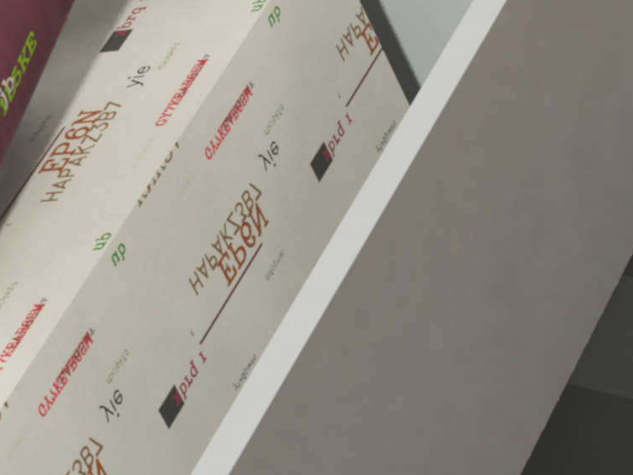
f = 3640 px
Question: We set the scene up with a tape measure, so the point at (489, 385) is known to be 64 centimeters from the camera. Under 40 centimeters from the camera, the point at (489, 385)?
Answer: No

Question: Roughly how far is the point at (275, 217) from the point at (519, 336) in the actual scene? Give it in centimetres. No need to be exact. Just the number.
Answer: 5

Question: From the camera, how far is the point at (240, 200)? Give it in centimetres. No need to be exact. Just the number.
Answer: 64

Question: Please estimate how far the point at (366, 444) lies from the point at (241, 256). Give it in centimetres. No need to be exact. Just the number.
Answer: 7

